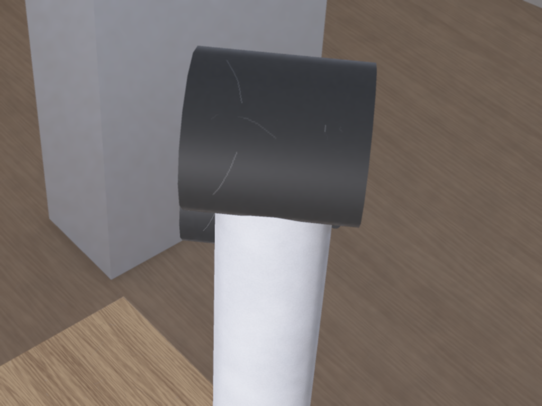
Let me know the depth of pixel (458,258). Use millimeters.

roughly 2649 millimeters

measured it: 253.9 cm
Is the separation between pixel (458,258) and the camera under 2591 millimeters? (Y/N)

Y

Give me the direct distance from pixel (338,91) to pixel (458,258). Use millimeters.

roughly 2156 millimeters

